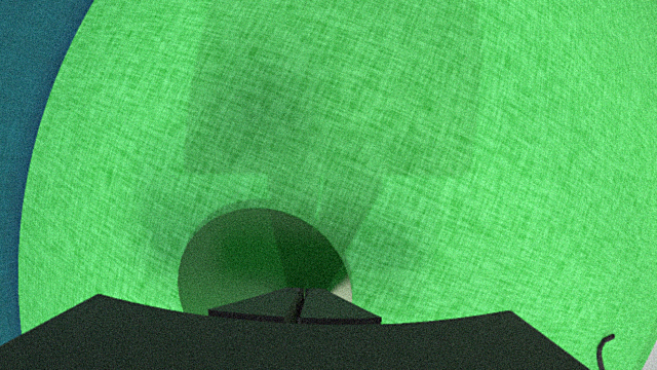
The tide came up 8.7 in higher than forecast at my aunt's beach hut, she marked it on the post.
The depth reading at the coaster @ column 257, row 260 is 5.8 in.
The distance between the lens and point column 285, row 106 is 5.9 in.
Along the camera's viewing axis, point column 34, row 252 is 5.8 in out.
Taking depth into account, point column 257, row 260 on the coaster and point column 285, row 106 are 3.2 in apart.
